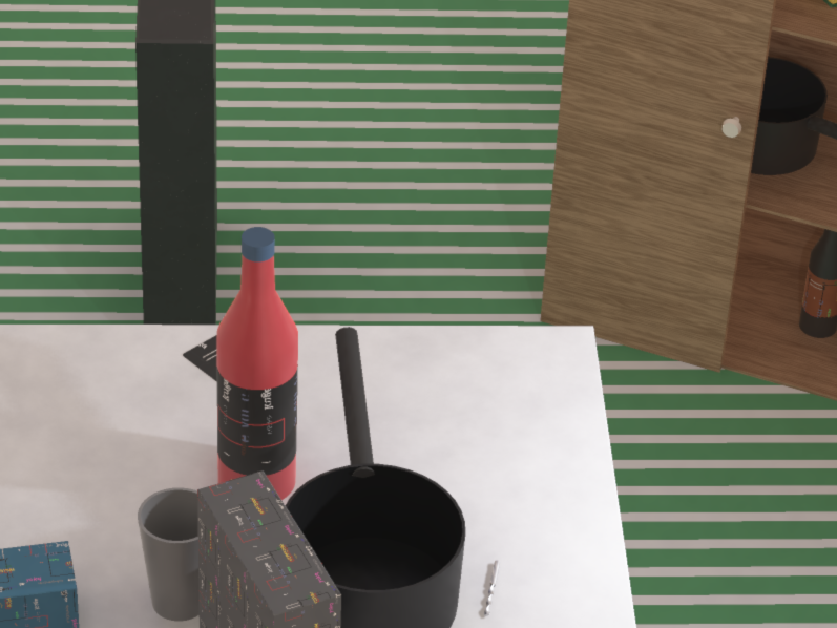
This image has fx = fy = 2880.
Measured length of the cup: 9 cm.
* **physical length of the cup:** 9 cm
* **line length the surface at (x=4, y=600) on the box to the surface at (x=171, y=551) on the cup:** 11 cm
